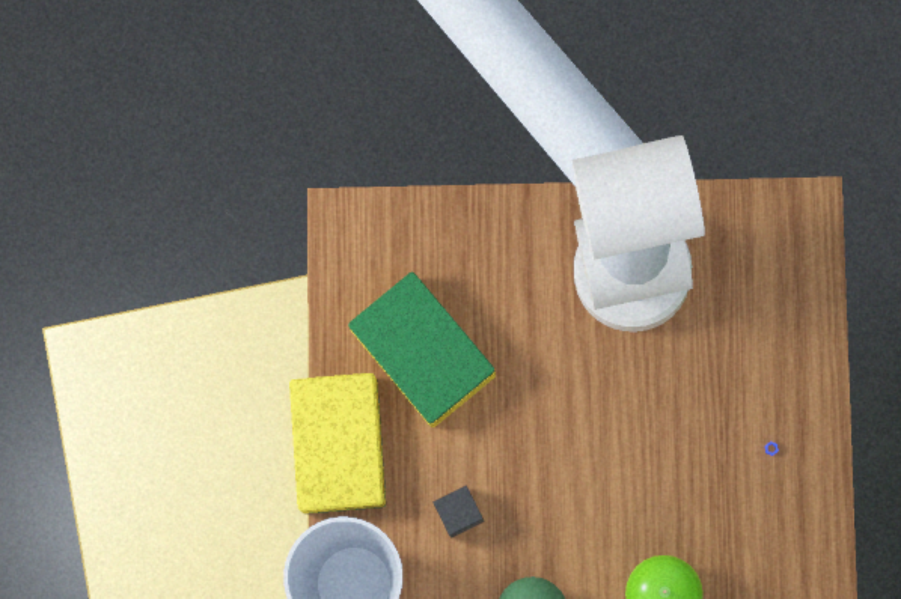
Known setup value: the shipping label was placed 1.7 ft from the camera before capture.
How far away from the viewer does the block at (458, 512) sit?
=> 7.5 ft.
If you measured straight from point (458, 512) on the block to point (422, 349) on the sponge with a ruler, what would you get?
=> 0.4 ft.
